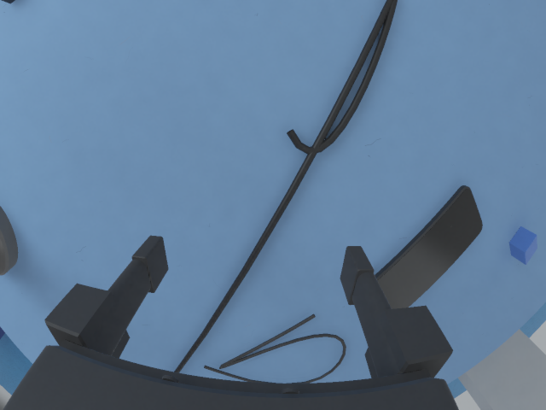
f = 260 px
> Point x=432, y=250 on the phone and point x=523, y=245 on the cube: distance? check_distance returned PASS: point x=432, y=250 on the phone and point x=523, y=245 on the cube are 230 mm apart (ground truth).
230 mm.
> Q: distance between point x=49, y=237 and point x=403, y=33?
438 mm.
